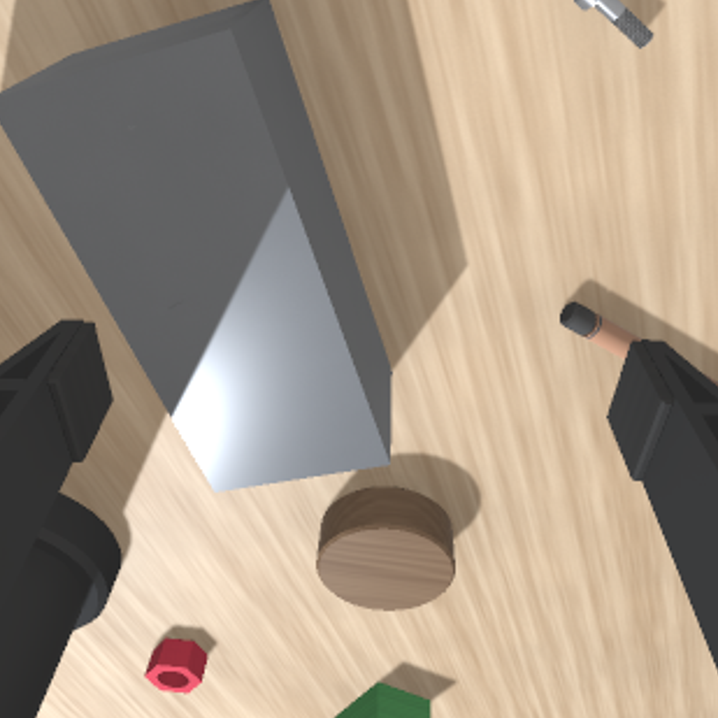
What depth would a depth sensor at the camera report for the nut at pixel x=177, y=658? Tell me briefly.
354mm, roughly.
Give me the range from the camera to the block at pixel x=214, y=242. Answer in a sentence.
The block at pixel x=214, y=242 sits about 157mm away.
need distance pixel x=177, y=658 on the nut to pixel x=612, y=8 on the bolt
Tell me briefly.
~350mm
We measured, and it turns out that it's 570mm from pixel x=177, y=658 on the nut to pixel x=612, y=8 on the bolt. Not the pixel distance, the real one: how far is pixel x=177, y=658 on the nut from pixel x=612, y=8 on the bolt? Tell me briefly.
Straight line: 570mm.
